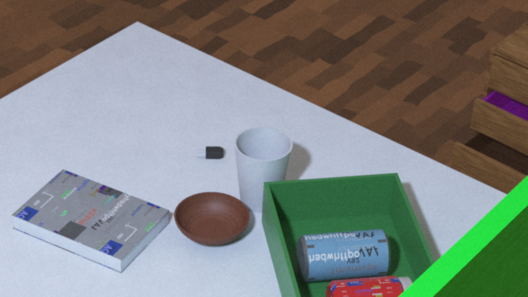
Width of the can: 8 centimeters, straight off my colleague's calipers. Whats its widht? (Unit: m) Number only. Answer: 0.08
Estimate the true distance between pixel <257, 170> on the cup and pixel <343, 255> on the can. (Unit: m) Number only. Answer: 0.24
